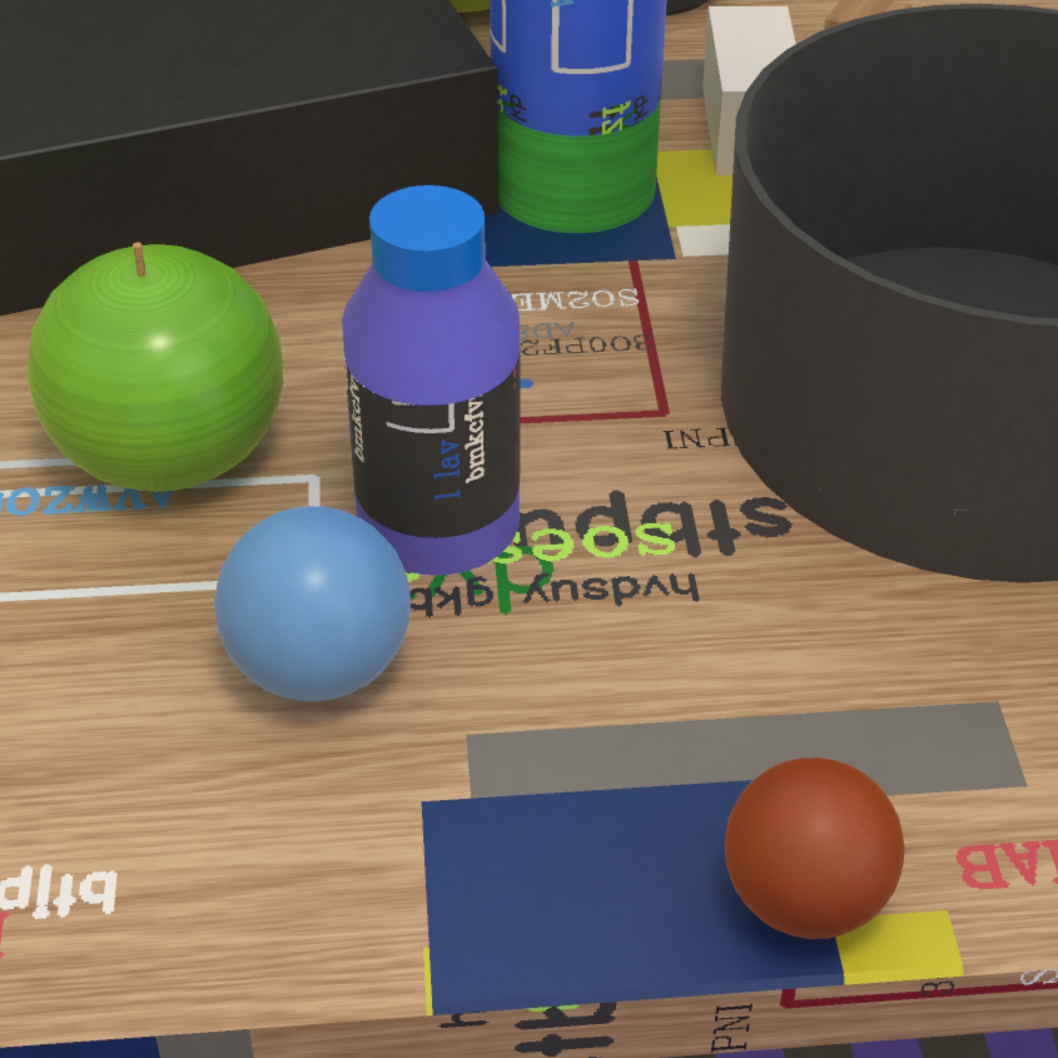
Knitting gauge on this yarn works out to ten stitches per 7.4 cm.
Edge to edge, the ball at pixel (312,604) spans 5 cm.
